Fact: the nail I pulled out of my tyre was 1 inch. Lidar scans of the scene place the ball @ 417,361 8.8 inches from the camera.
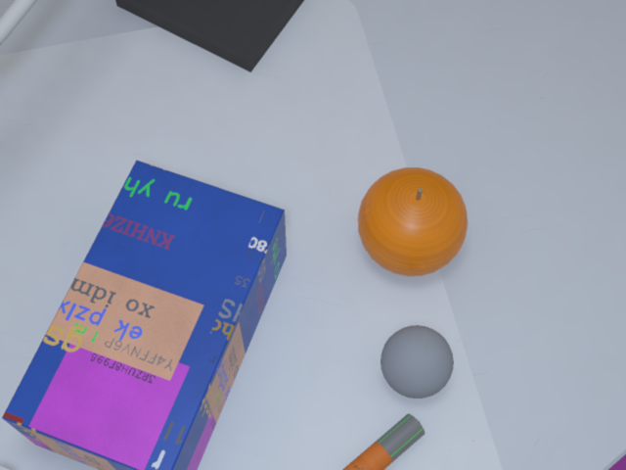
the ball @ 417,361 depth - 8.8 inches
